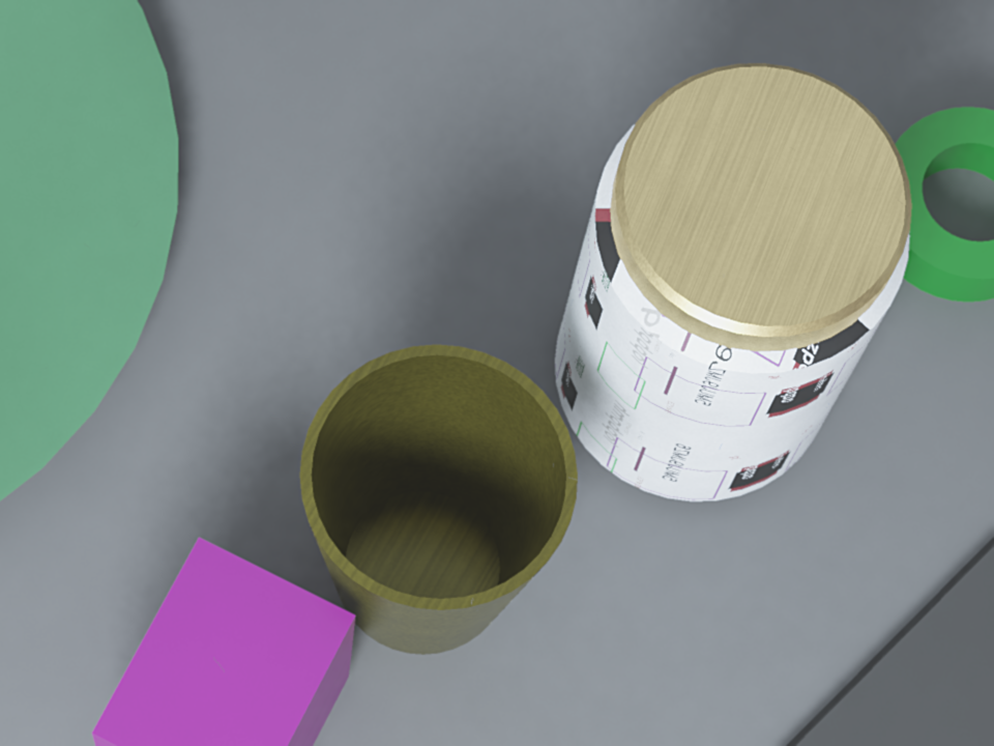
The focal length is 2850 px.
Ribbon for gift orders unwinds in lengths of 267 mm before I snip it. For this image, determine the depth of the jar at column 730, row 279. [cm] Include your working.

Actual size ≈ 7.9 cm
Endpoints: (594, 205), (859, 356)
Size in the image = √((859 − 594)² + (356 − 205)²) = 305 px
Depth = focal length × actual size ÷ size in the image = 2850 × 7.9 ÷ 305 = 73.8 cm
